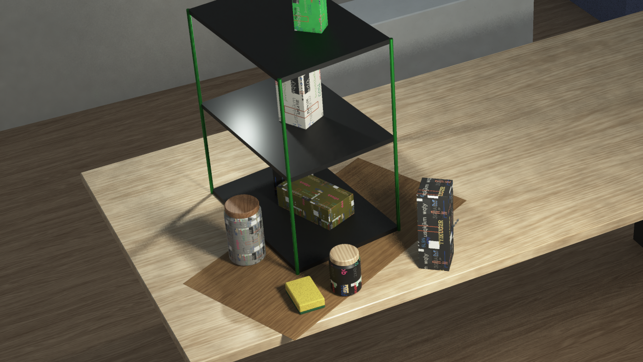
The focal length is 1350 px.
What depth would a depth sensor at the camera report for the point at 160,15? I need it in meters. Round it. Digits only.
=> 5.3
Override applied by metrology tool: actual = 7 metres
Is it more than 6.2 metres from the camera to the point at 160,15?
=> Yes.
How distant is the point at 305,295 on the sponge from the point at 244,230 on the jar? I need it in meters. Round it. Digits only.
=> 0.3
